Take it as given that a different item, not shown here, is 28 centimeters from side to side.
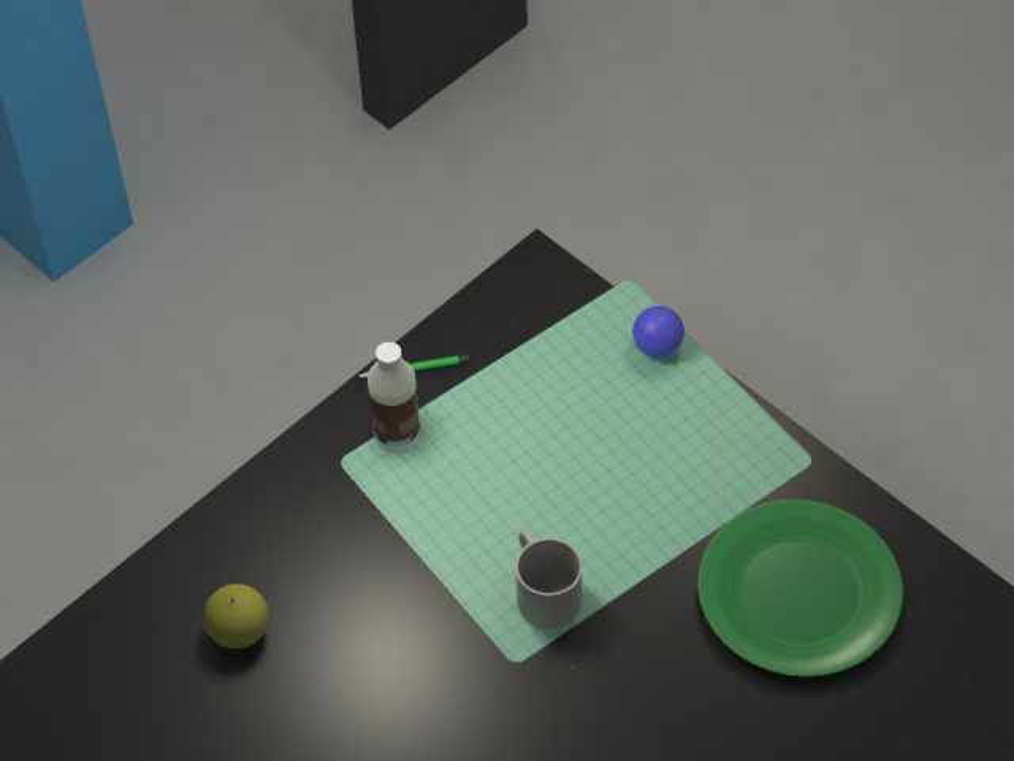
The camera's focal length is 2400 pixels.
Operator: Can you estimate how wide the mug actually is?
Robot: Around 8 centimeters.
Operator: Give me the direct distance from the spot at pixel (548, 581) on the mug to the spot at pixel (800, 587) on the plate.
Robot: Around 30 centimeters.
